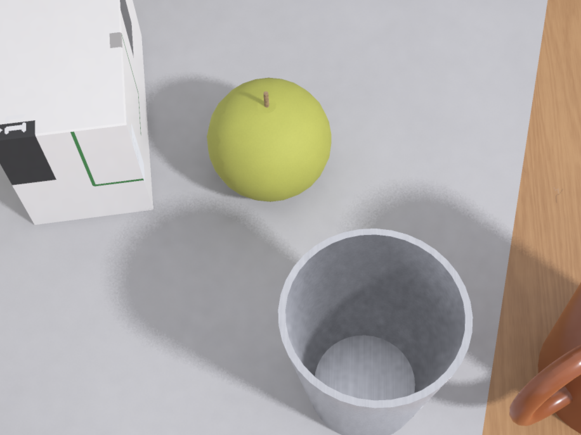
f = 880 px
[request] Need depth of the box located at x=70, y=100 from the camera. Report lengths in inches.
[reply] 16.8
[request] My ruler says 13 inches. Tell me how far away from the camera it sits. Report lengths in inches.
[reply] 13
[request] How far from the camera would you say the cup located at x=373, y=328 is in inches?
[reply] 13.4
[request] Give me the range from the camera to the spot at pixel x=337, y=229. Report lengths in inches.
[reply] 14.7
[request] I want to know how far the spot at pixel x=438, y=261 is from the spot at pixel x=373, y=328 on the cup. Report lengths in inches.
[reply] 2.5
